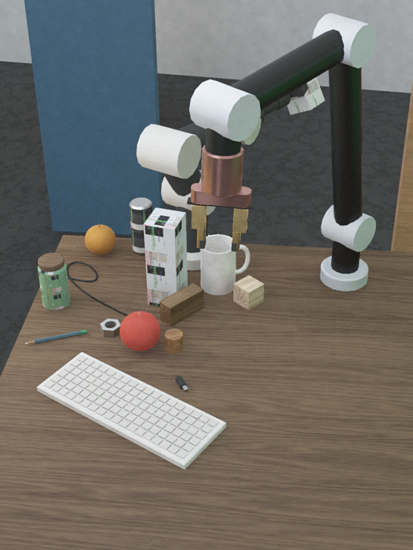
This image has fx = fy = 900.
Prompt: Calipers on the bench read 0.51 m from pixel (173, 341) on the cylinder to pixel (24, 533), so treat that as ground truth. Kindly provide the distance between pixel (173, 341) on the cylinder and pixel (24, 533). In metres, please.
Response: 0.51 metres

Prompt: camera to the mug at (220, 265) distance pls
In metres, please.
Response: 1.96 metres

